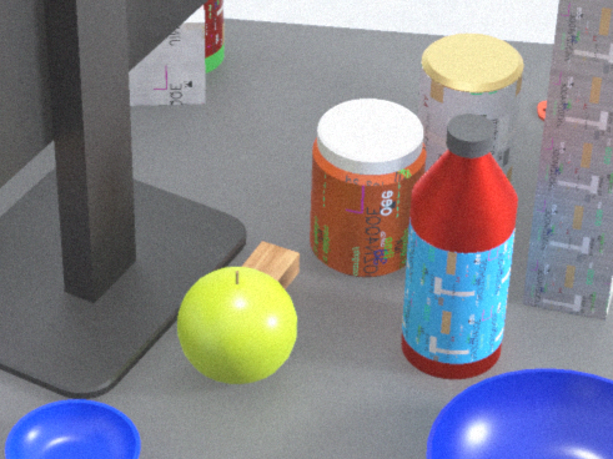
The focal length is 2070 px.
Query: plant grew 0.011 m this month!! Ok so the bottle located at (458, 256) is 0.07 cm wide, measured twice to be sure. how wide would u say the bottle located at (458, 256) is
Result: Roughly 0.07 m. The 0.07 cm figure must have the wrong number or unit.
